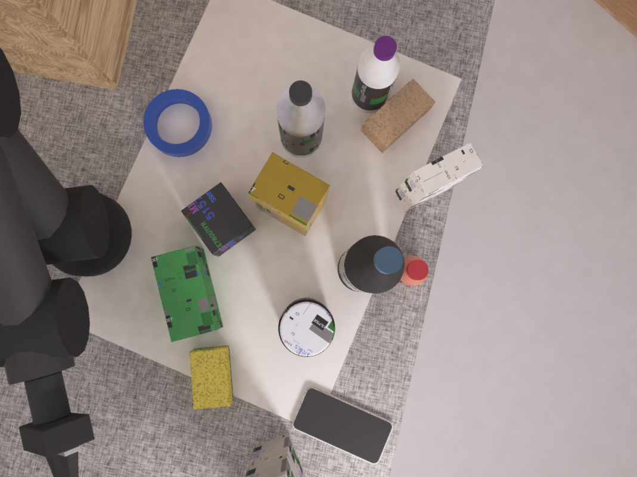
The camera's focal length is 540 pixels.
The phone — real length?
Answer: 15 centimeters.
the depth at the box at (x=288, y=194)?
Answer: 75 centimeters.
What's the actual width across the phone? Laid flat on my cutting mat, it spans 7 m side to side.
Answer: It looks closer to 7 centimeters, so I'd double-check that 7 m.
